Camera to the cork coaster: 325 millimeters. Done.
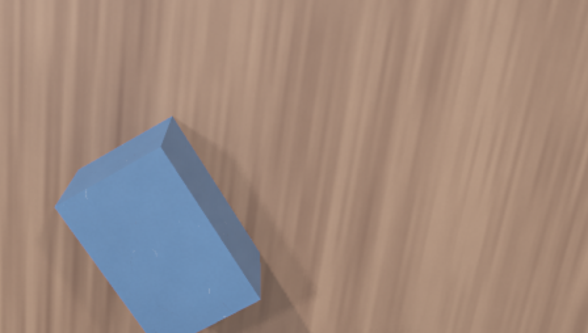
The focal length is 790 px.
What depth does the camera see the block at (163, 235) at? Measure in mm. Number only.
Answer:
212
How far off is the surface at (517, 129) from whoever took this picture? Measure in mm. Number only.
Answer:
239
